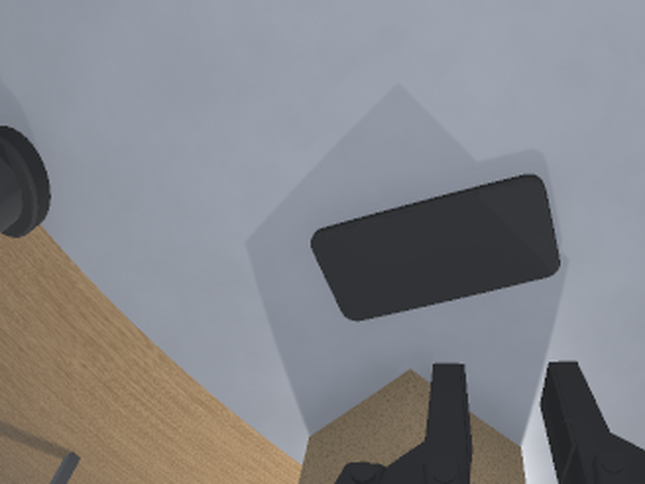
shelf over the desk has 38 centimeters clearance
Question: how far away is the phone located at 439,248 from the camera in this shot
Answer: 31.2 centimeters.

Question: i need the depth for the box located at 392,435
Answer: 33.3 centimeters.

